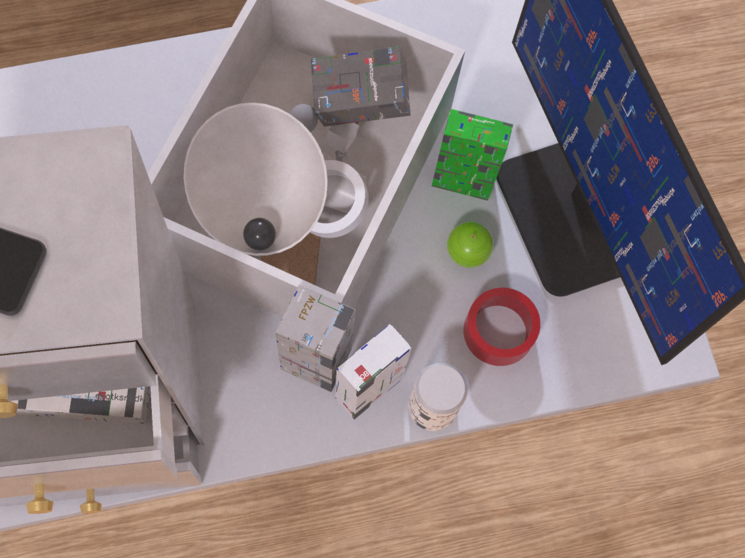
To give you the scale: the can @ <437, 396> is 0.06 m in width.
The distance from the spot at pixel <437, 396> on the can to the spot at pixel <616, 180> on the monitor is 0.34 m.
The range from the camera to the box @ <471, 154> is 1.4 m.
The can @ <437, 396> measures 0.06 m across.
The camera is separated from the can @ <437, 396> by 1.31 m.
